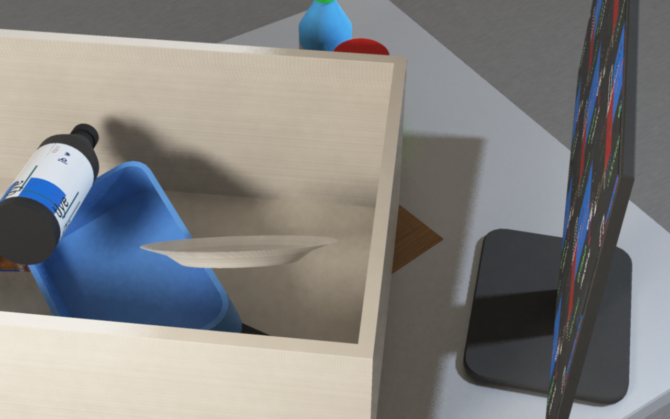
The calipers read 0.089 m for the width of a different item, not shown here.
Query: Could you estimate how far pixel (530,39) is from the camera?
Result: 2.695 m.
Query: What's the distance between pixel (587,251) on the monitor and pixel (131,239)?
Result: 0.564 m.
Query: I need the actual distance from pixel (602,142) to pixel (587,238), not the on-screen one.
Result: 0.071 m.
